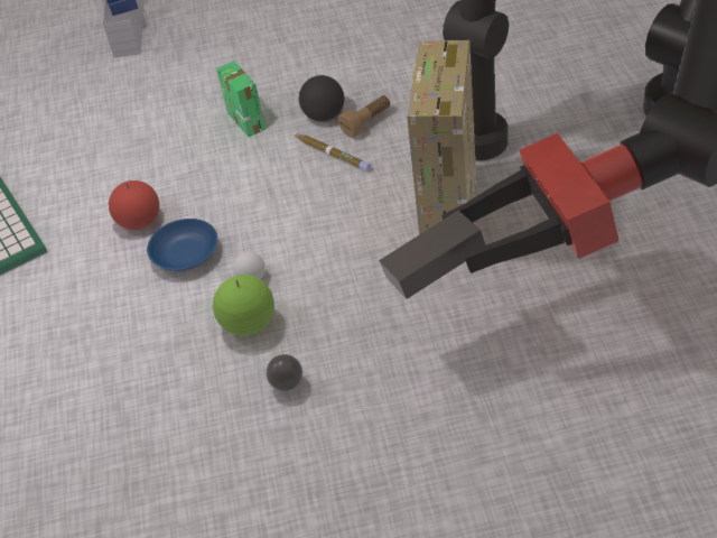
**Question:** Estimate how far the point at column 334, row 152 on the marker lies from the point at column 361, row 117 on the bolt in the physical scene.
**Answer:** 70 mm.

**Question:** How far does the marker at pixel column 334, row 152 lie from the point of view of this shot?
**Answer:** 1562 mm.

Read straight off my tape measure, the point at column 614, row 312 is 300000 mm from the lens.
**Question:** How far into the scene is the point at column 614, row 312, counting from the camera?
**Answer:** That 300000 mm doesn't fit this picture. I'd estimate 1321 mm.

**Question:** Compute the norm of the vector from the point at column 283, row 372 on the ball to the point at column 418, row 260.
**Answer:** 202 mm.

